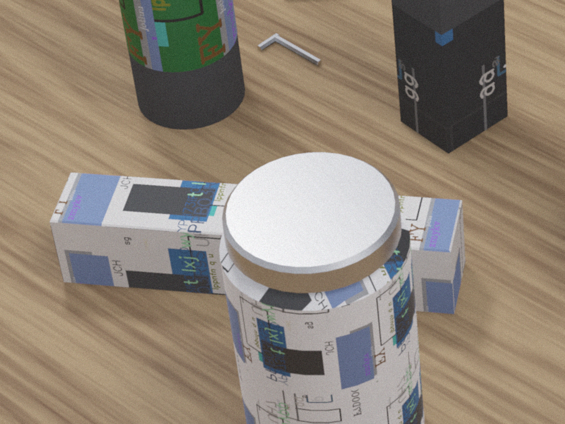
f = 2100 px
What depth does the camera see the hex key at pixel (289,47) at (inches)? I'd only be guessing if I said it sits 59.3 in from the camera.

46.6

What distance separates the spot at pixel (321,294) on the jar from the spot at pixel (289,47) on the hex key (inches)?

13.8

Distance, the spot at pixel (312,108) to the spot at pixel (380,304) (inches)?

11.6

